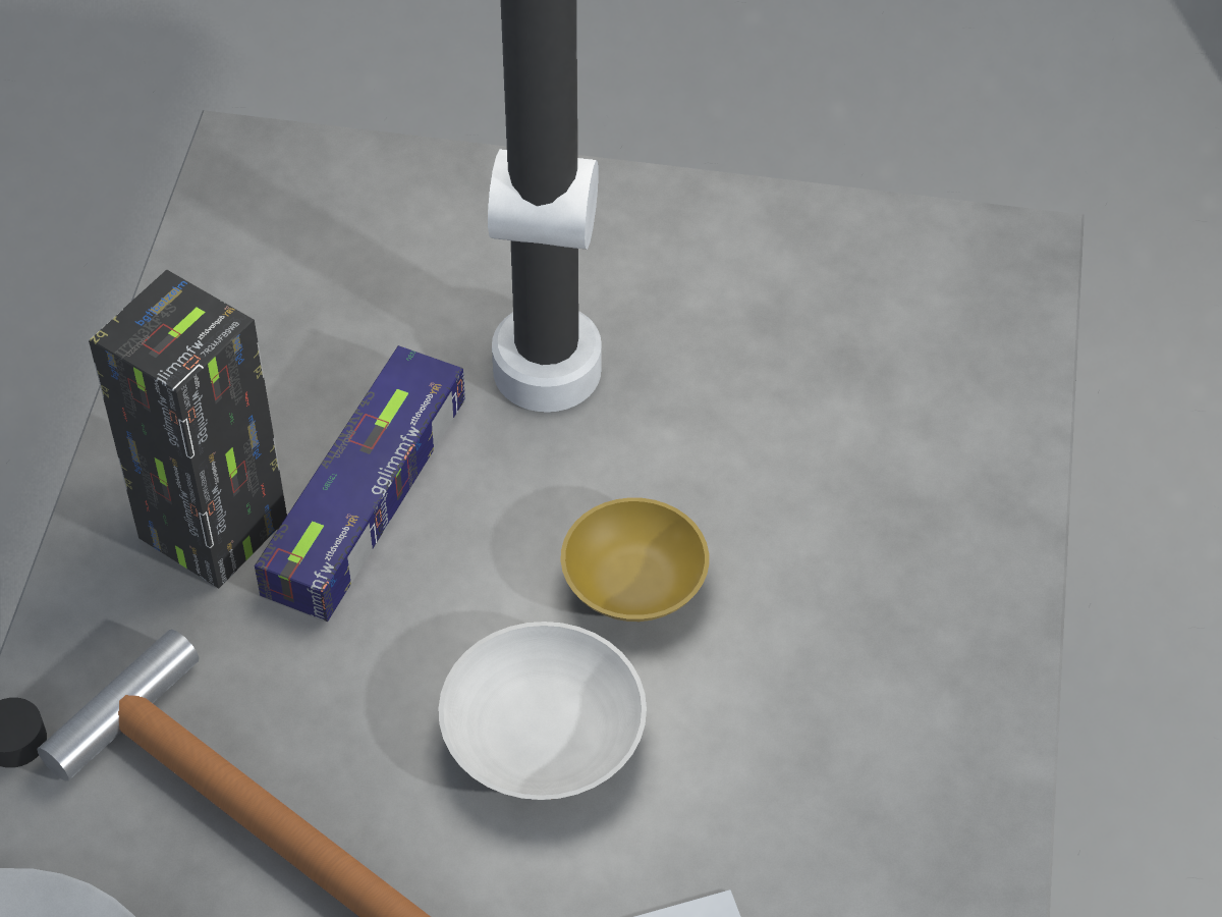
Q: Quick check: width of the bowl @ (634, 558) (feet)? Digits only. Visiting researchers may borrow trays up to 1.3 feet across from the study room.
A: 0.3
